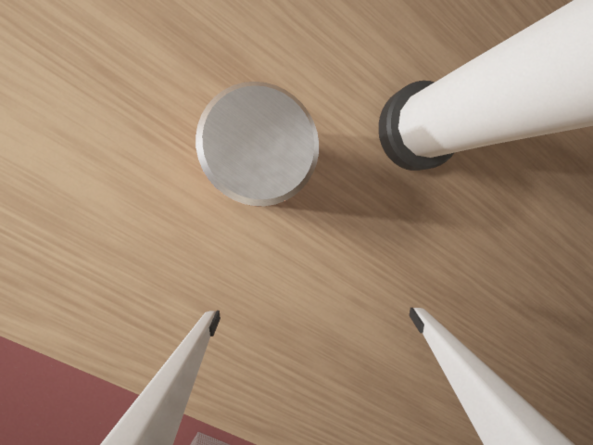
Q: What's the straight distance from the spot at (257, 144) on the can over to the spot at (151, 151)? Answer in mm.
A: 142
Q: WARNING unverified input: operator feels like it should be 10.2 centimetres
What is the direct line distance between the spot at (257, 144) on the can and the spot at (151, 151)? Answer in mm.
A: 142
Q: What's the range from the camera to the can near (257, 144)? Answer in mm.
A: 161
